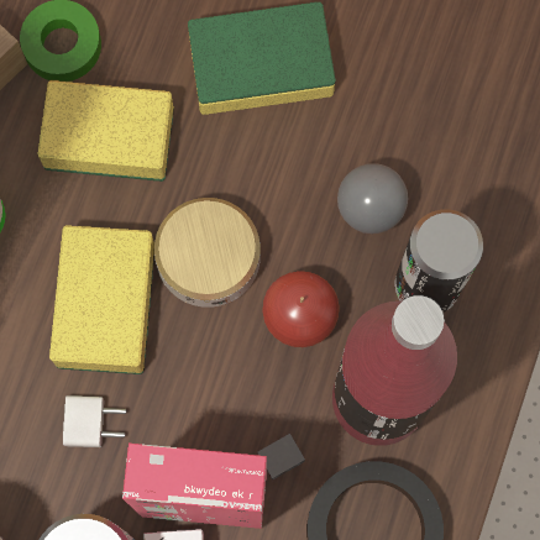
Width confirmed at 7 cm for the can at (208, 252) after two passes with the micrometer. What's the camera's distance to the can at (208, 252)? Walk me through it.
Actual span ≈ 7.0 cm (given)
Endpoints: (155, 252), (260, 252)
Span in pixels = 260 - 155 = 105 px
Focal length ≈ 1450 px
Distance from the camera = focal length × actual span / span in pixels = 1450 × 7.0 / 105 = 96.7 cm
